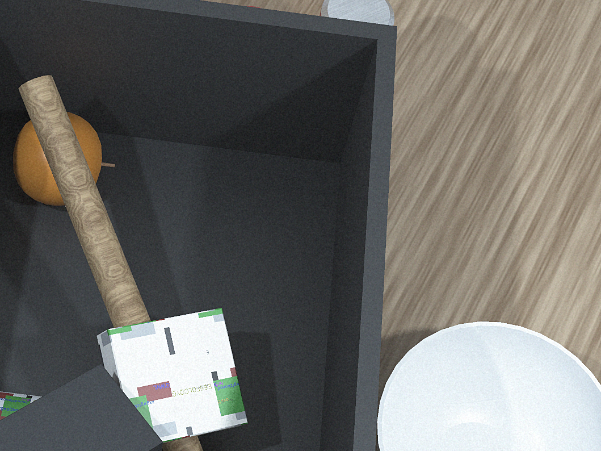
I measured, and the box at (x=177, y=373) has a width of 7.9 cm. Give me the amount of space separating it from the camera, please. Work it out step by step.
Real size = 7.9 cm (your figure)
Edge pixels: (121, 389), (234, 364)
Size in pixels = sqrt((234 - 121)^2 + (389 - 364)^2) = 116 px
Focal length ≈ 1420 px
Distance from the camera = focal length * real size / size in pixels = 1420 * 7.9 / 116 = 96.7 cm
